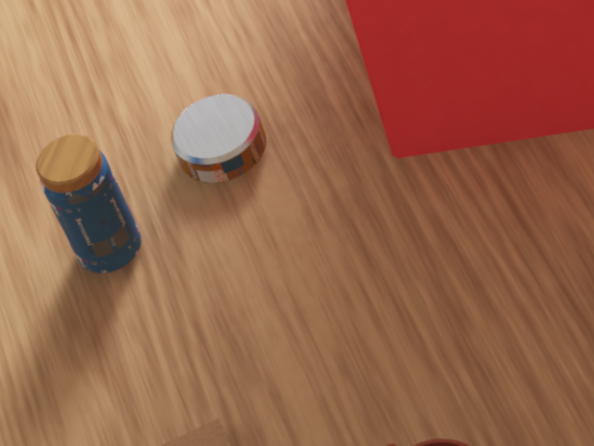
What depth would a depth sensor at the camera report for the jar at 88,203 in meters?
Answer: 1.82 m
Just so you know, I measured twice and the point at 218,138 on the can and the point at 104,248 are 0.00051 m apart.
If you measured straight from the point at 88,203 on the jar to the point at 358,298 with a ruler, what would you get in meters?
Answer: 0.25 m
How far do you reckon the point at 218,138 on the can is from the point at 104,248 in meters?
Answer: It looks closer to 0.15 m, so I'd double-check that 0.00051 m.
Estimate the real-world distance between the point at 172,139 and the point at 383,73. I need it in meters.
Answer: 0.23 m
